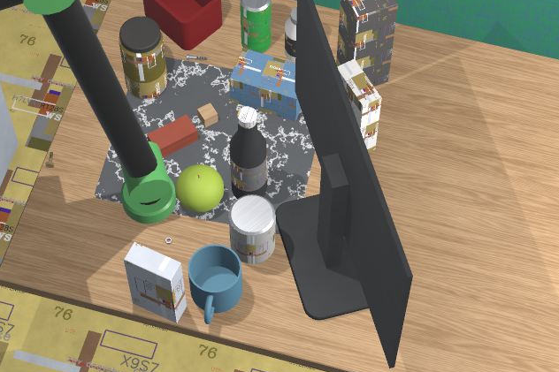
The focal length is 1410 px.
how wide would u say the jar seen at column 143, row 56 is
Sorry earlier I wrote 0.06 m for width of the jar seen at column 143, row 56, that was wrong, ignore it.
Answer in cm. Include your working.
Depth ≈ 237.7 cm
Edge pixels: (122, 60), (163, 54)
Size in pixels = √((163 - 122)² + (60 - 54)²) = 41 px
True size = depth × size in pixels / focal length = 237.7 × 41 / 1410 = 6.9 cm
